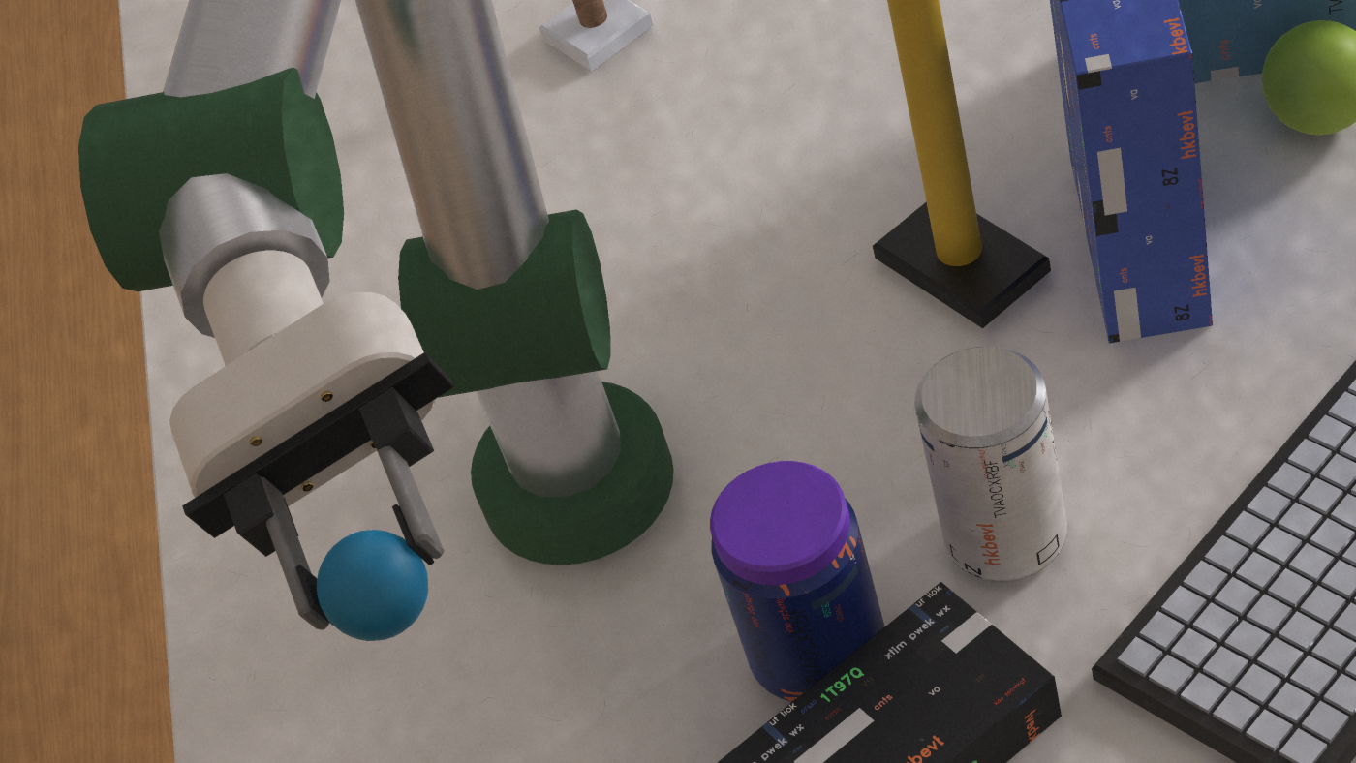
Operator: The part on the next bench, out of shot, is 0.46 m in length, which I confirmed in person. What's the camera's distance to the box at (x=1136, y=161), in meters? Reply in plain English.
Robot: Depth: 1.284 m.
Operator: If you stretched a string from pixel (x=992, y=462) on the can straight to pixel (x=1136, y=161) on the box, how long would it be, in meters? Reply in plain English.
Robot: The distance is about 0.187 m.
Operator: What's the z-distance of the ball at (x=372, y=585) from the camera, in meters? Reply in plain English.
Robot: 0.926 m, roughly.
